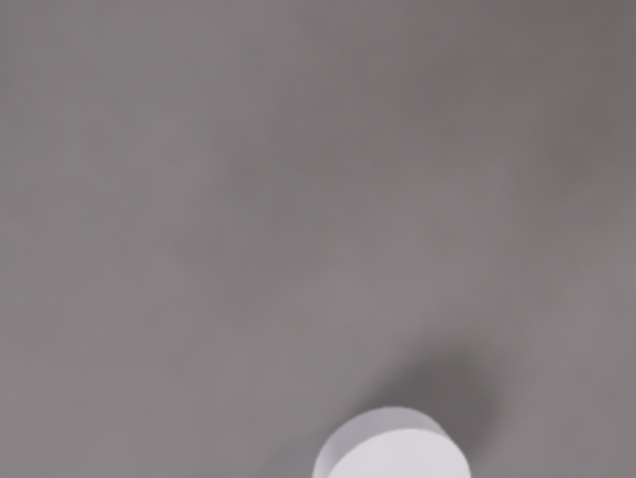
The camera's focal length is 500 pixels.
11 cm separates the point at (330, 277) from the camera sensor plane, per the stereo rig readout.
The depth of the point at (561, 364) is 11.9 cm.
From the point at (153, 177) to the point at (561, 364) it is 11 cm.
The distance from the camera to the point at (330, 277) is 11 cm.
